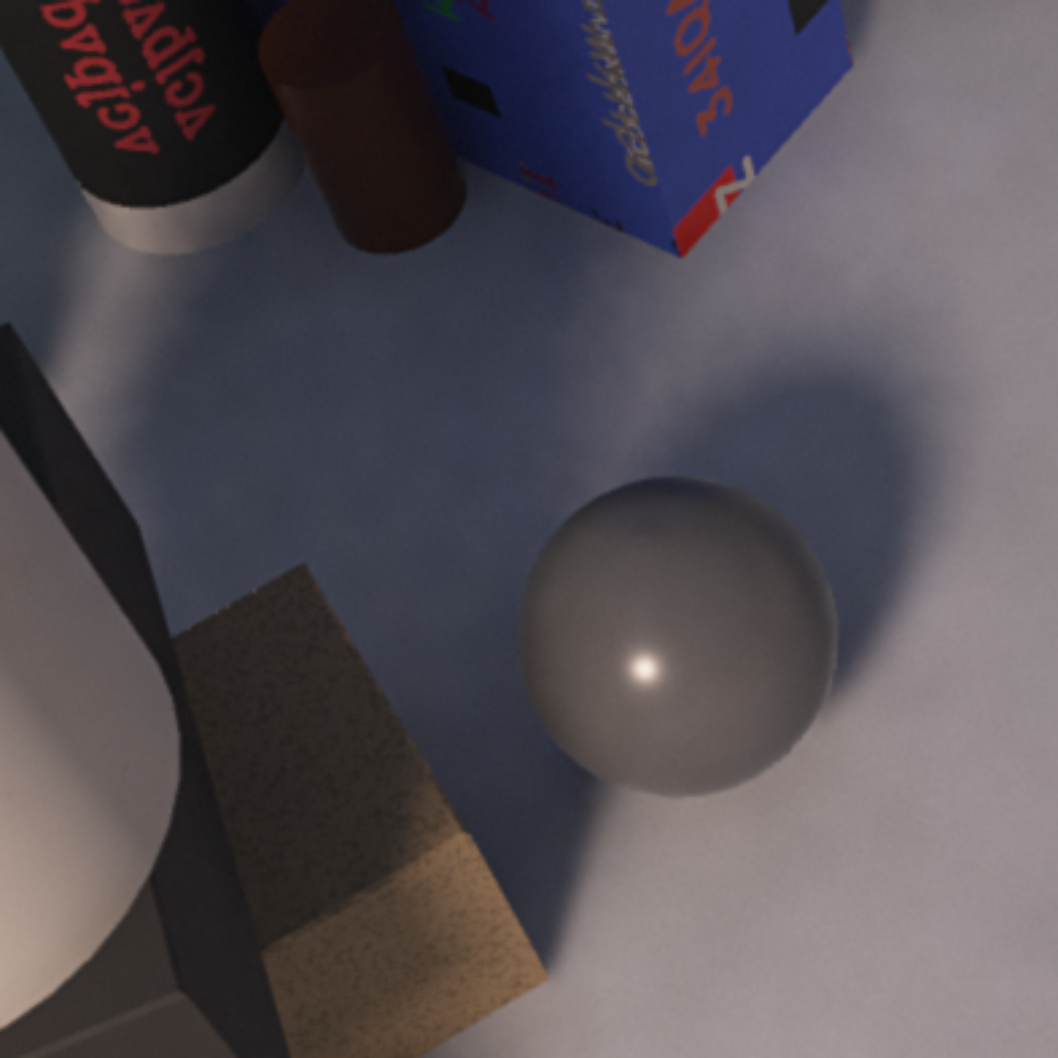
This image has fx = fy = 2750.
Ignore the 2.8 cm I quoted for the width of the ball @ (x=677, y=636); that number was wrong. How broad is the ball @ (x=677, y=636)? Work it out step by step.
Distance ≈ 47.2 cm
Endpoints: (563, 523), (790, 750)
Apparent size = √((790 - 563)² + (750 - 523)²) = 321 px
Real size = distance × apparent size / focal length = 47.2 × 321 / 2750 = 5.5 cm
